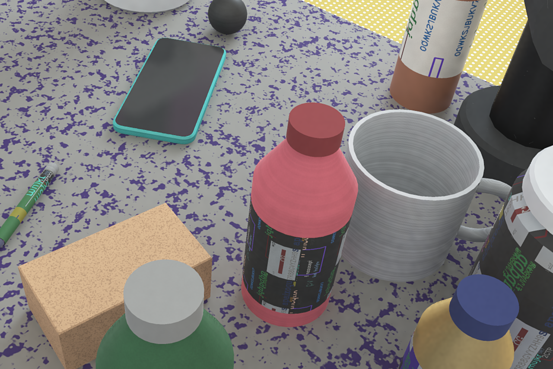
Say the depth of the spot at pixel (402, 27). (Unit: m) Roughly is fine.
2.24 meters
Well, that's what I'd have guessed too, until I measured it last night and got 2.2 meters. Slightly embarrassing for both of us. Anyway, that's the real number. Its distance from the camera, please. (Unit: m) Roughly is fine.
2.2 meters
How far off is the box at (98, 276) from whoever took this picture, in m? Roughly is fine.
0.38 meters
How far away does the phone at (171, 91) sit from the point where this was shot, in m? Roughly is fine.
0.57 meters
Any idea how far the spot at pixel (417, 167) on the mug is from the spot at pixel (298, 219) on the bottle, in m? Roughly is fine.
0.17 meters
